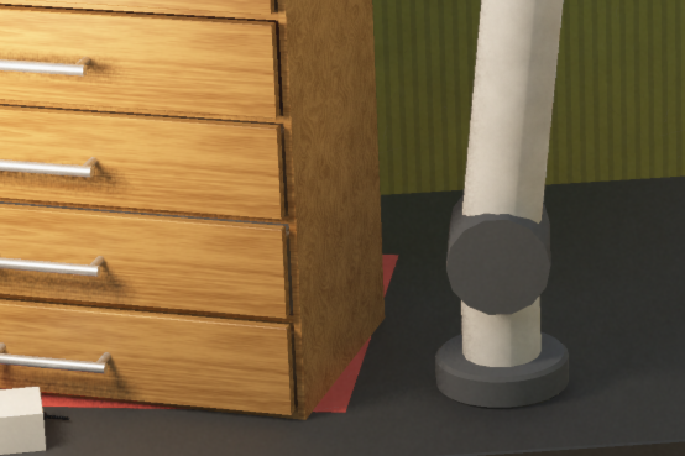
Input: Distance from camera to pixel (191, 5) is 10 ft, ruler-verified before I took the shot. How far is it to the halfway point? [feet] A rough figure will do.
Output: 5 ft
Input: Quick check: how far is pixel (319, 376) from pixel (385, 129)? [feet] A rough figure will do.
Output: Roughly 2 ft
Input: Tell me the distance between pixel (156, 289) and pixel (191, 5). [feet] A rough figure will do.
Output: Roughly 1 ft
